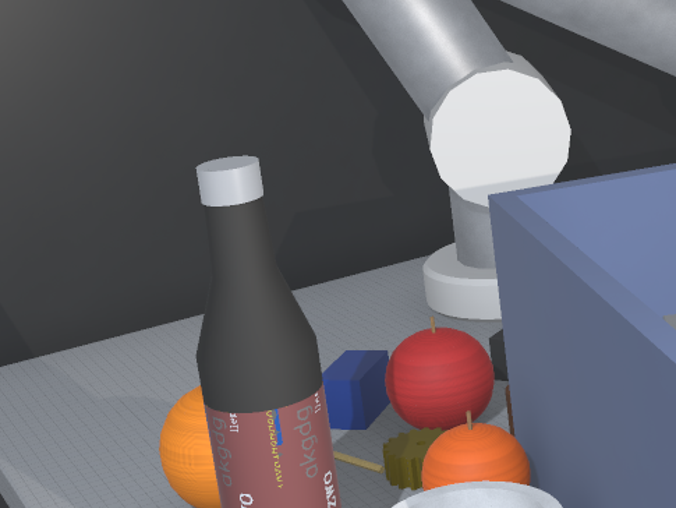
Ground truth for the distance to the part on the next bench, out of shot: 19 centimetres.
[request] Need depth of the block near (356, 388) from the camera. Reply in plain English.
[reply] About 99.2 centimetres.
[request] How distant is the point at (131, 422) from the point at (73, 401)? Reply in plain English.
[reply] I'd say 7.7 centimetres.
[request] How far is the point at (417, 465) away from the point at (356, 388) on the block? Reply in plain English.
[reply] Just about 10.7 centimetres.
